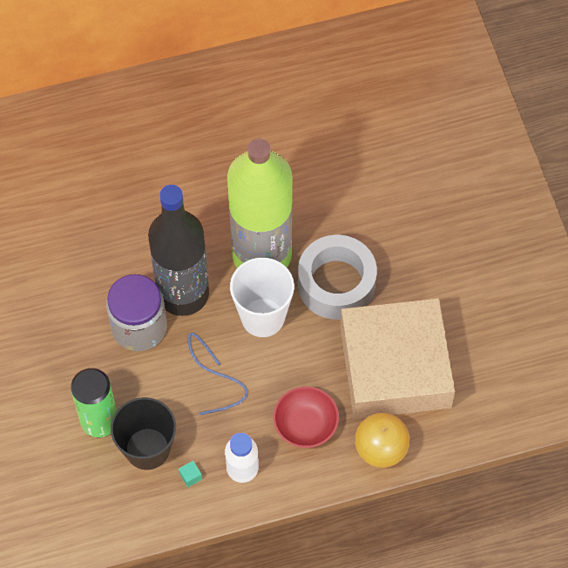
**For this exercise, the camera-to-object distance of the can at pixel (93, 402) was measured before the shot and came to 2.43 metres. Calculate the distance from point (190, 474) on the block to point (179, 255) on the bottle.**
0.3 metres

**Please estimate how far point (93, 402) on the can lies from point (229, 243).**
0.37 metres

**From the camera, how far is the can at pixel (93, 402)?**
2.43 metres

